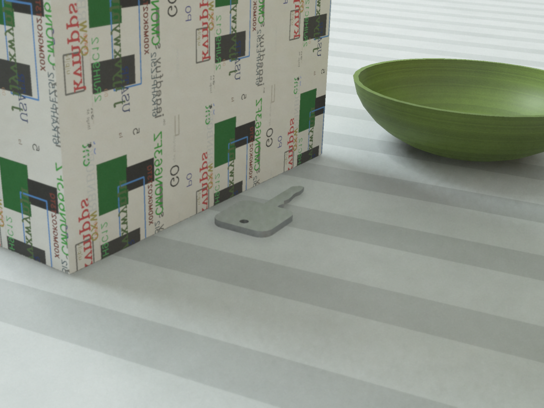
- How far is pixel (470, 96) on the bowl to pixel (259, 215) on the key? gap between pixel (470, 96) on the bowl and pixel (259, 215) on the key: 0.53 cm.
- It looks closer to 21.7 cm, so I'd double-check that 0.53 cm.
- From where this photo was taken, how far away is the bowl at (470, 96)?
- Looks like 49.9 cm.
